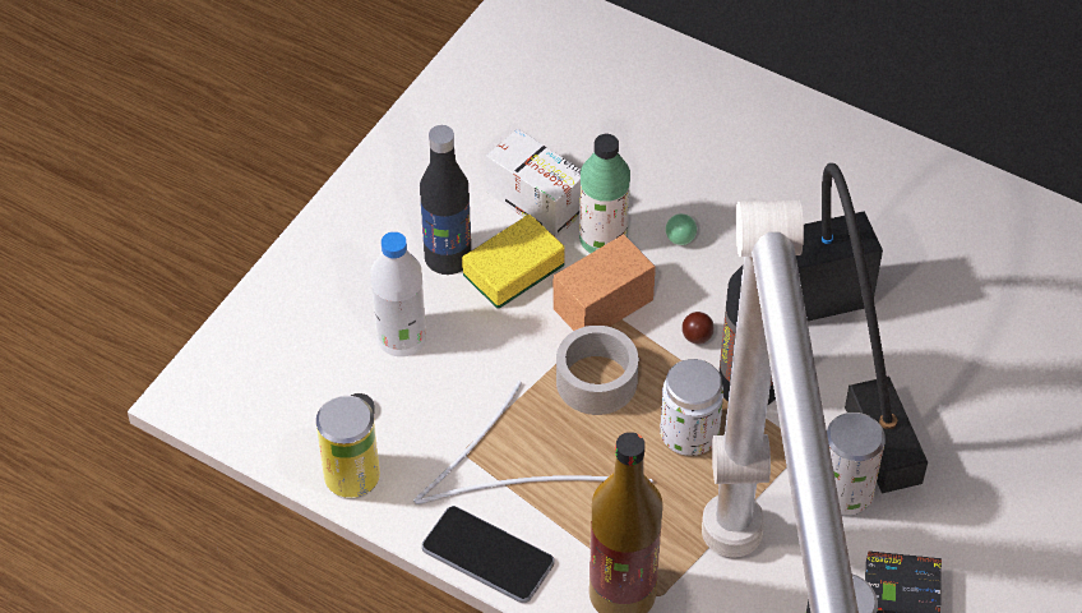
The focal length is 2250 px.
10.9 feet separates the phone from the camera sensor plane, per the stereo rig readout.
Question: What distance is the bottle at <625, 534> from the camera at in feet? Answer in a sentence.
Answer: The depth is 10.1 feet.

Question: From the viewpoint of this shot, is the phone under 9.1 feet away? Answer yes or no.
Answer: no

